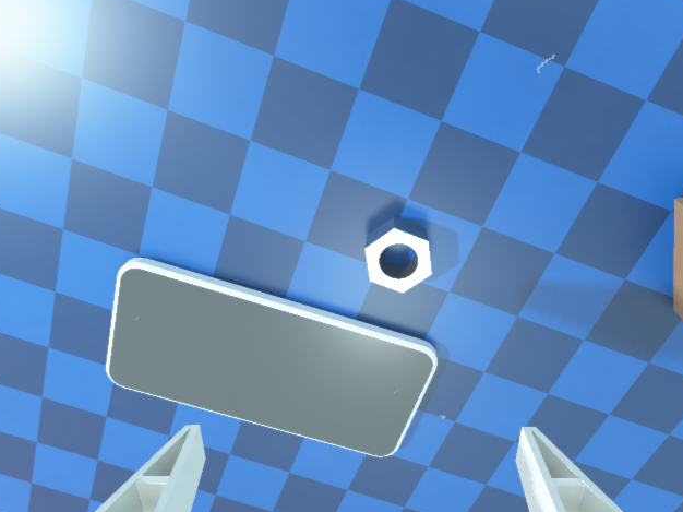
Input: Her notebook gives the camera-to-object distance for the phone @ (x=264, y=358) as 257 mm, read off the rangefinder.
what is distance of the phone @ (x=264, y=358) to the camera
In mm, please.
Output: 257 mm
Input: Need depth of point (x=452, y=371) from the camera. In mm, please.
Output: 262 mm
